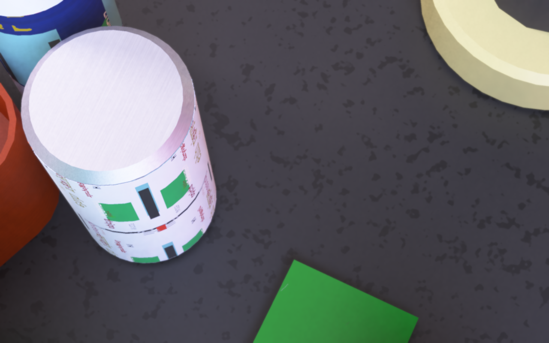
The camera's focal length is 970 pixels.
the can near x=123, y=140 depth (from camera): 35.9 cm
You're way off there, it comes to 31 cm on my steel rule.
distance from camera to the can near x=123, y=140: 31 cm
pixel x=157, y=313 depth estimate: 39.8 cm
